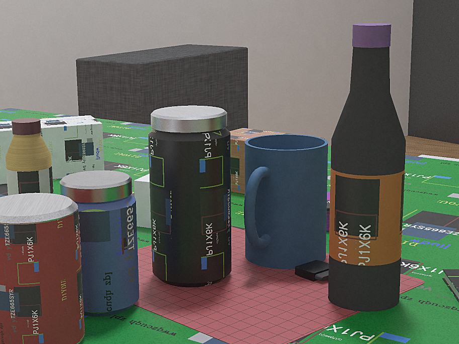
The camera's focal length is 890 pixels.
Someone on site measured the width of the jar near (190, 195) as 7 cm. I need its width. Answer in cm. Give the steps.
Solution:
Physical size ≈ 7.0 cm (as stated)
There's nothing to calculate: the width is 7.0 cm.
